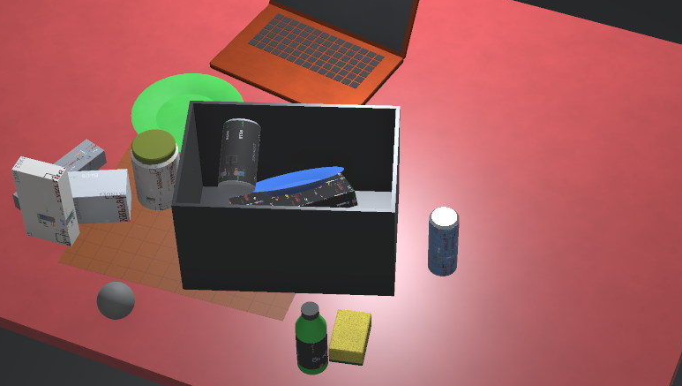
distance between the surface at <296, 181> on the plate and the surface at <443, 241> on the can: 0.3 metres
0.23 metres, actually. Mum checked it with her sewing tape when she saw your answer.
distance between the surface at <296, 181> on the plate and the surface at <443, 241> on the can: 0.23 metres
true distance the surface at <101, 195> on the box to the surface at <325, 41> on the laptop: 0.48 metres
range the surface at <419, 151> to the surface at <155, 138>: 0.39 metres
